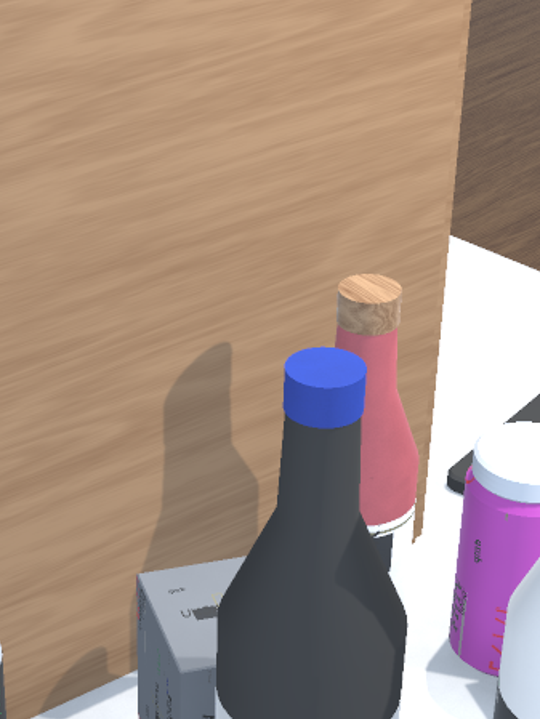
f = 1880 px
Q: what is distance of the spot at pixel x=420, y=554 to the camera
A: 1108 millimeters
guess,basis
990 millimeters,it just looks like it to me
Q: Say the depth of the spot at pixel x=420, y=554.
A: 1108 millimeters
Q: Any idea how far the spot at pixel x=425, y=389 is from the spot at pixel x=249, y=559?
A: 349 millimeters
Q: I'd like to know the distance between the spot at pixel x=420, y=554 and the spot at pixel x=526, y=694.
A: 364 millimeters
